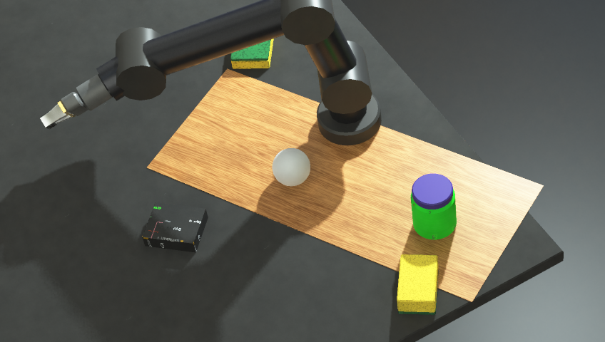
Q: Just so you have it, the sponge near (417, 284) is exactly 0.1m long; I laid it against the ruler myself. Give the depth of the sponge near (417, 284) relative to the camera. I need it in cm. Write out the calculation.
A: Actual span = 10.0 cm (as stated)
Endpoints: (415, 314), (419, 255)
Apparent span = √((419 − 415)² + (314 − 255)²) = 59 px
Focal length ≈ 1470 px
Depth = focal length × actual span ÷ apparent span = 1470 × 10.0 ÷ 59 = 249.2 cm
